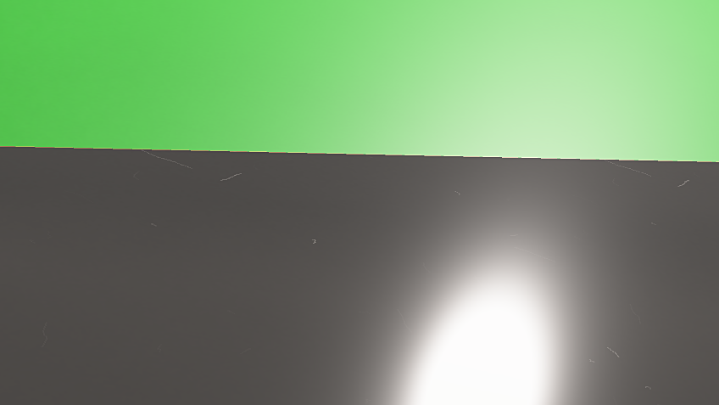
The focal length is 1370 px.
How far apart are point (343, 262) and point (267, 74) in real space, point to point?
7.7 centimetres

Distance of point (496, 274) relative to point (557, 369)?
2.1 centimetres

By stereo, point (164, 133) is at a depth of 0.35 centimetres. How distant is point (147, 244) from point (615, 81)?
13.7 centimetres

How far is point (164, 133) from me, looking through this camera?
Roughly 21.2 centimetres. The 0.35 centimetres figure must have the wrong number or unit.

